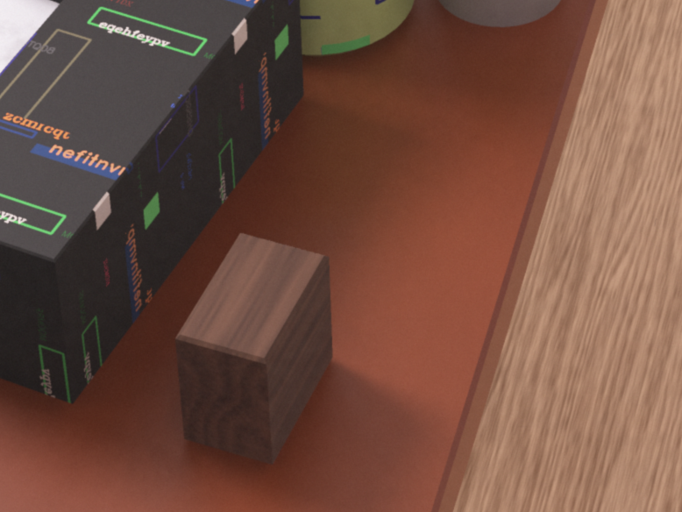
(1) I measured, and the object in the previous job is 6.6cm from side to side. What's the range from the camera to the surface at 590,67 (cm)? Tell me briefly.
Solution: 241.3 centimeters.
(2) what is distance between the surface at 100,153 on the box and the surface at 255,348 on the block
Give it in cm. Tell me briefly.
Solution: roughly 9.7 centimeters
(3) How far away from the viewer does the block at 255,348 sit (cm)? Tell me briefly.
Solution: Somewhere near 100.1 centimeters.
